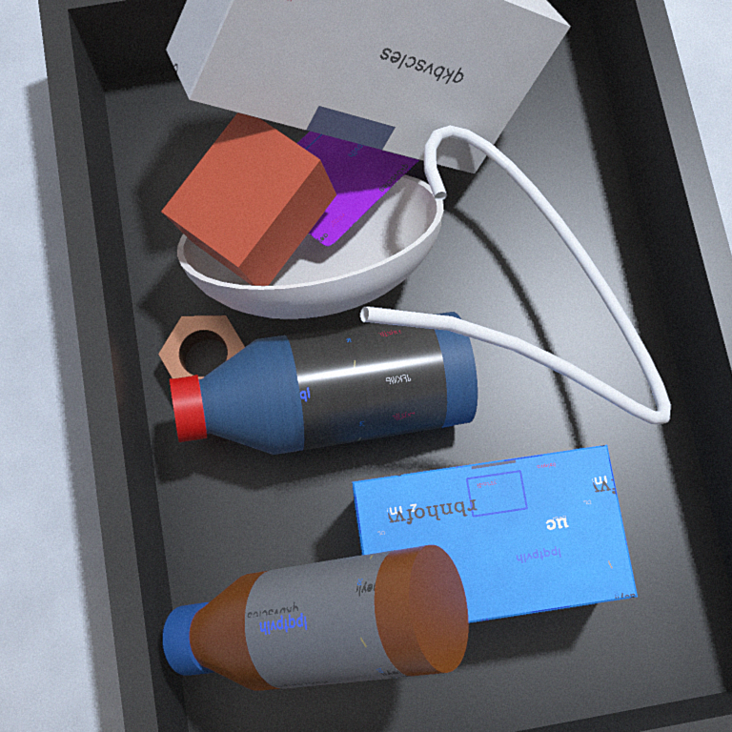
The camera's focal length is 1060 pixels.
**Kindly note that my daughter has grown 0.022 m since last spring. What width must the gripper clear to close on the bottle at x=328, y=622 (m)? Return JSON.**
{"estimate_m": 0.047}

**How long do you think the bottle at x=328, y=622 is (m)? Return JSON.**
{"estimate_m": 0.132}

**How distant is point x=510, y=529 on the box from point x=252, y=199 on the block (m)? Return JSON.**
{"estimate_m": 0.184}

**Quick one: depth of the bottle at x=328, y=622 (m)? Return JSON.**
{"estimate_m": 0.404}

